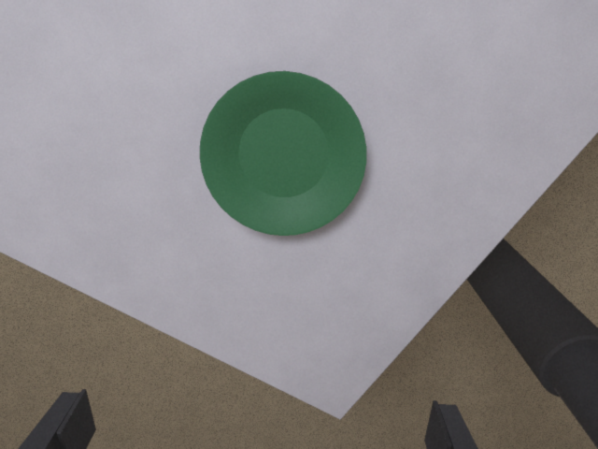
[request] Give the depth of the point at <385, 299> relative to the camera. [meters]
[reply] about 0.48 meters
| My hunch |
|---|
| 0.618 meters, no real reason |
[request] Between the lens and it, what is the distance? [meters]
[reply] about 0.48 meters
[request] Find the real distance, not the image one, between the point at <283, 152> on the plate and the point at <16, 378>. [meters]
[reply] about 1.448 meters
